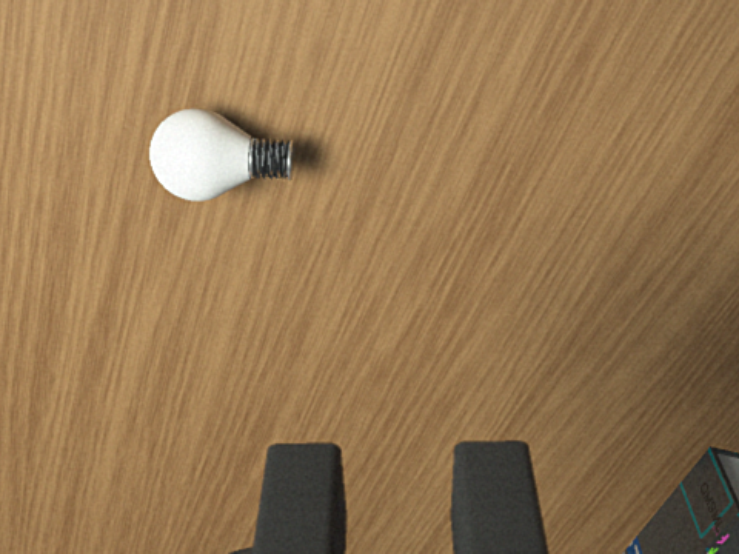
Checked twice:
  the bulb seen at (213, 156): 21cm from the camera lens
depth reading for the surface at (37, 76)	22.2cm
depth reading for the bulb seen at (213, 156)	21cm
